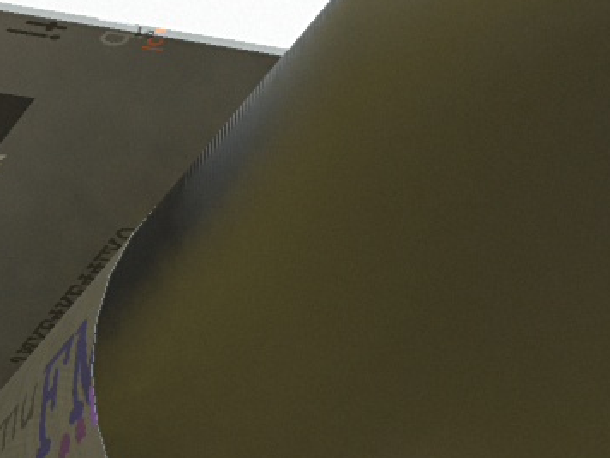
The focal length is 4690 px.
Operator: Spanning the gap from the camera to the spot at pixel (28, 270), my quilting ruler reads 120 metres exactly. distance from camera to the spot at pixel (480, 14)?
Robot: It's 0.55 metres away.
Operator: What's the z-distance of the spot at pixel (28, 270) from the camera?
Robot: It looks closer to 0.7 metres, so I'd double-check that 120 metres.
